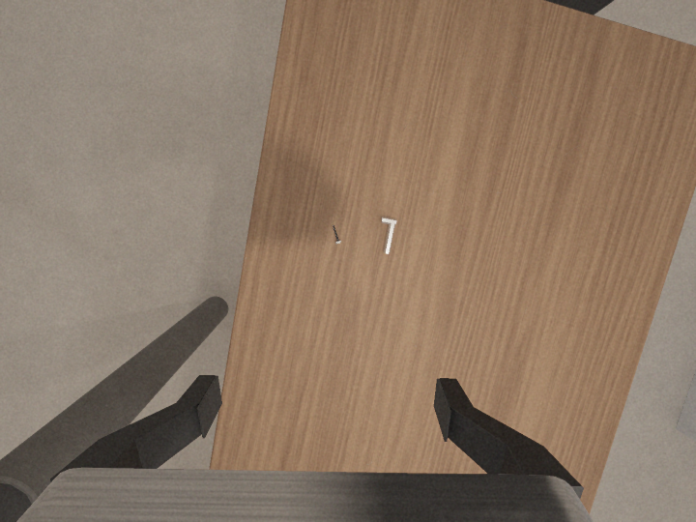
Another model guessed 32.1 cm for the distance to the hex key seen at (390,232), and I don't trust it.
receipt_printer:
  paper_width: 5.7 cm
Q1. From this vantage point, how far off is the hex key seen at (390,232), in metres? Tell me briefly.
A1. Close to 0.388m.

